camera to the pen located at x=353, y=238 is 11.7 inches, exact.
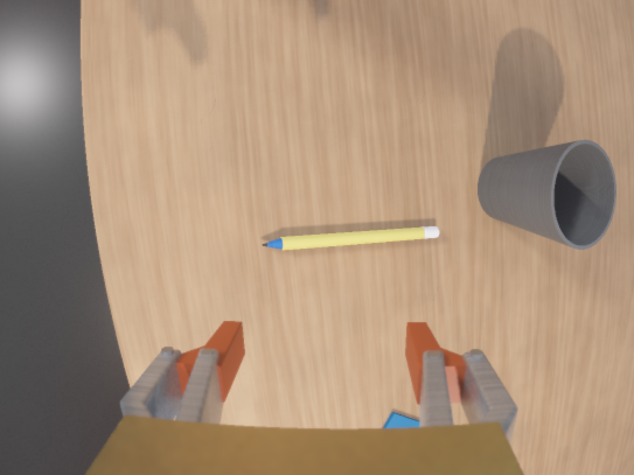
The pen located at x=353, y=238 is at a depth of 11.7 inches.
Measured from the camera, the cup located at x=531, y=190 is 10.5 inches away.
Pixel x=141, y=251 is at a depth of 10.4 inches.
